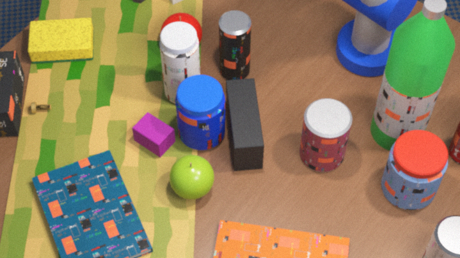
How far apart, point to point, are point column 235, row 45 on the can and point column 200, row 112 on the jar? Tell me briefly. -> Around 0.15 m, point to point.
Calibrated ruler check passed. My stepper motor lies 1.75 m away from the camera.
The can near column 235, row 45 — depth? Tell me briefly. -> About 1.37 m.
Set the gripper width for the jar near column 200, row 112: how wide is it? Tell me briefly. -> Around 0.08 m, I'd say.
